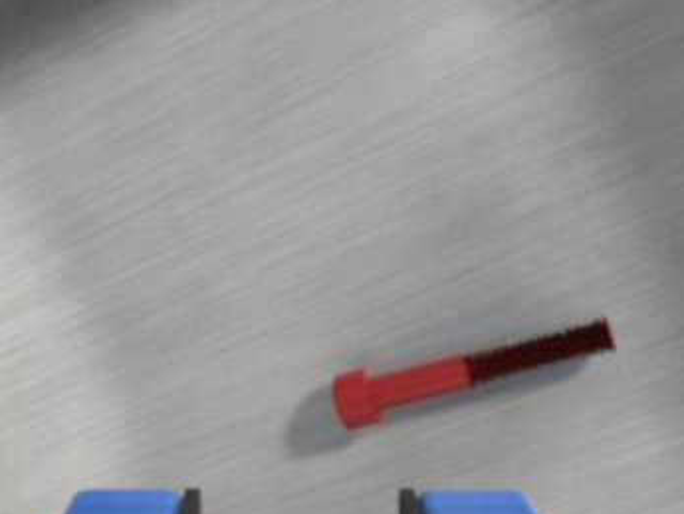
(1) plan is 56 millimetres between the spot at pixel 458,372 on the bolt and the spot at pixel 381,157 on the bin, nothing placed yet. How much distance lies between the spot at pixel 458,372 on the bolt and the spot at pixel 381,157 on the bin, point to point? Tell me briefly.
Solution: Straight line: 47 millimetres.
